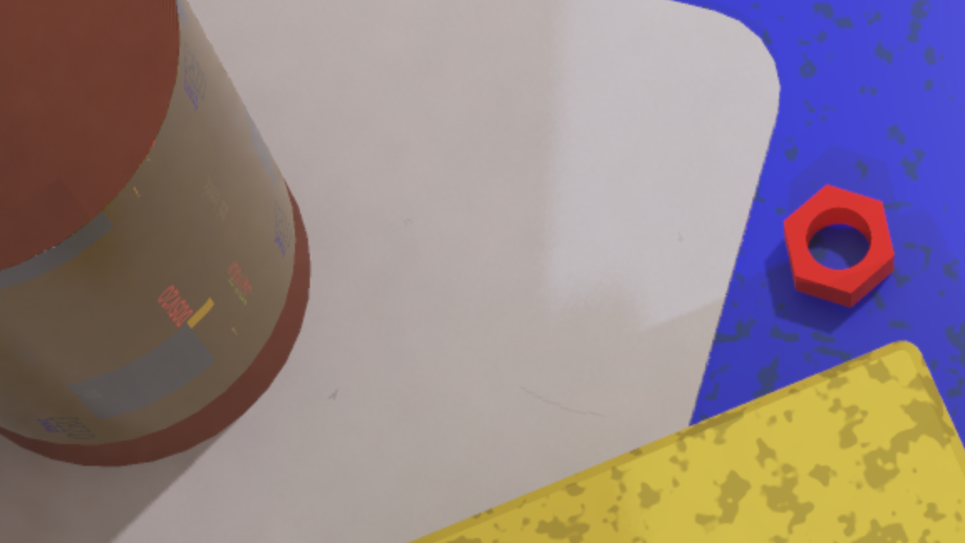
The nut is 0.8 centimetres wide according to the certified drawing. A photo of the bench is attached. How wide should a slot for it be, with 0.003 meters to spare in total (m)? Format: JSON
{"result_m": 0.011}
